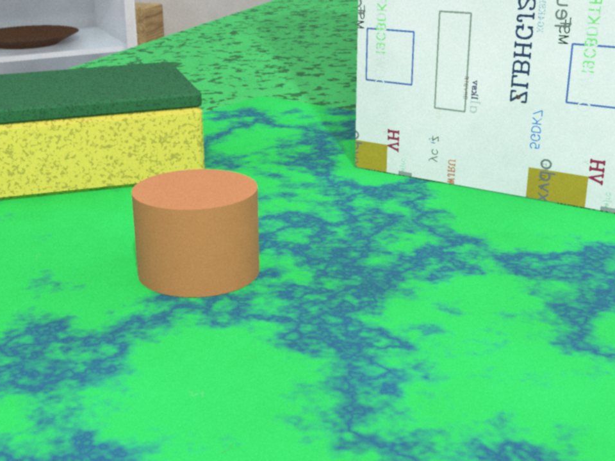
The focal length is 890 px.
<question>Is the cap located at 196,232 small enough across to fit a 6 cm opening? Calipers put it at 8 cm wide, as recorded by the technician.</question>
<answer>Nope</answer>
